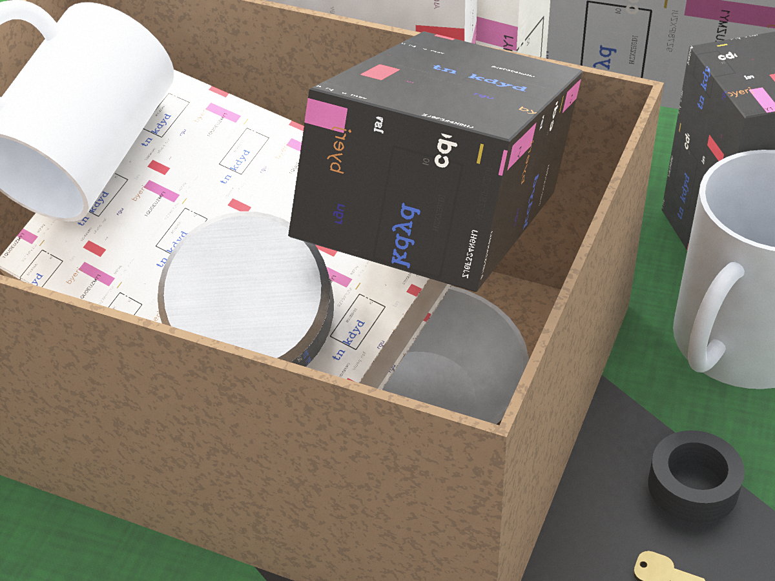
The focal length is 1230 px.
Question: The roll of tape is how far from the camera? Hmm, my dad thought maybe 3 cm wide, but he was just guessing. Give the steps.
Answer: Real size ≈ 4.8 cm
Edges: (651, 464), (740, 489)
Apparent size = √((740 − 651)² + (489 − 464)²) = 92 px
Depth = focal length × real size / apparent size = 1230 × 4.8 / 92 = 64.2 cm
